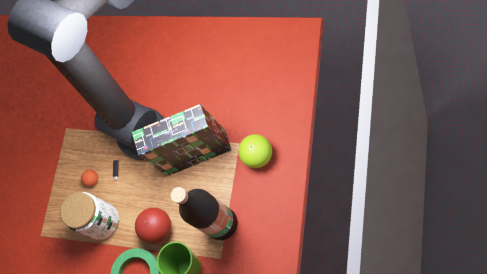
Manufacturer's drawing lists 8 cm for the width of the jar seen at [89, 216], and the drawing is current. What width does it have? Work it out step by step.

Physical size ≈ 8.0 cm, as given
No estimate is needed, so the answer is 8.0 cm.
